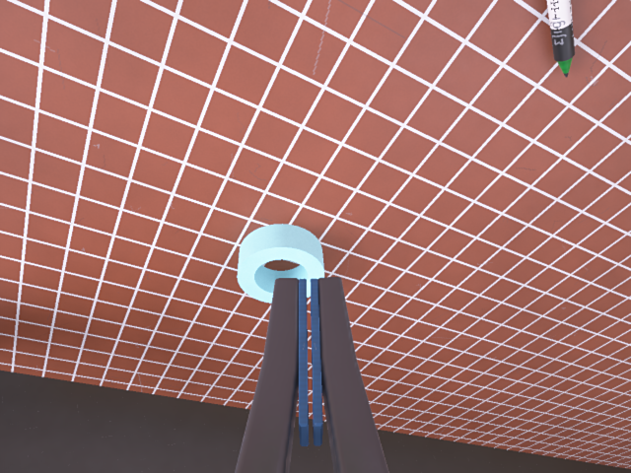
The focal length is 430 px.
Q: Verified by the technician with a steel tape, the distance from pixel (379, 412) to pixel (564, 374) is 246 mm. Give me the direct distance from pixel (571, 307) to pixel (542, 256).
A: Around 103 mm
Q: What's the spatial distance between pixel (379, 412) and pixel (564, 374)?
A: 246 mm
